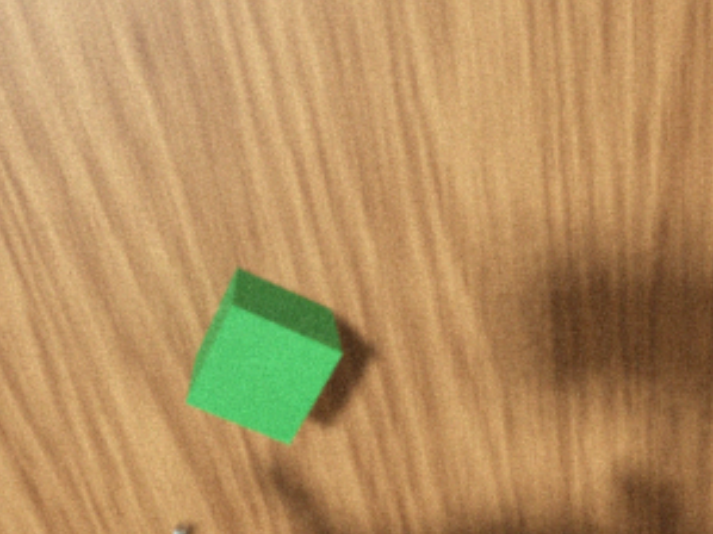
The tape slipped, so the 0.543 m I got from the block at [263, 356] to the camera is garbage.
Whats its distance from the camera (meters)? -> 0.183
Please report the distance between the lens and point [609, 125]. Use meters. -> 0.209
